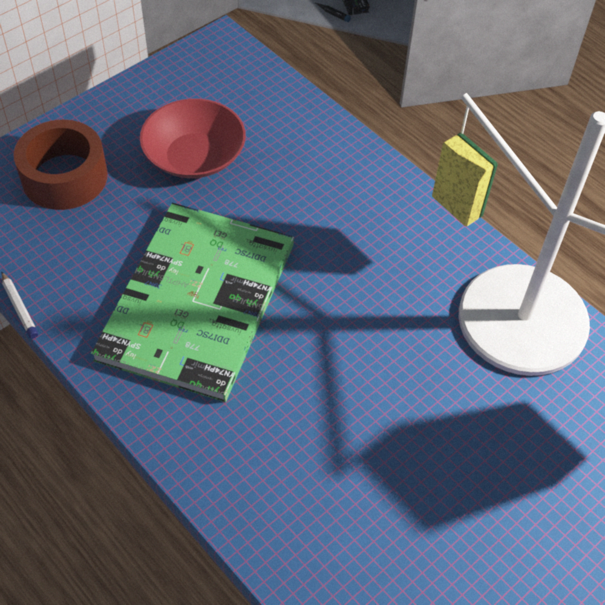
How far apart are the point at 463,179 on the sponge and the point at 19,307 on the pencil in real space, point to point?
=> It's about 50.7 cm.
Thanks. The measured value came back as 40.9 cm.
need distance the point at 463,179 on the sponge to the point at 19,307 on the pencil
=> It comes to 40.9 cm.
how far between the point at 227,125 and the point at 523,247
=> Straight line: 81 cm.
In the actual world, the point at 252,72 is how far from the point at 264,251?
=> I get 25.9 cm.
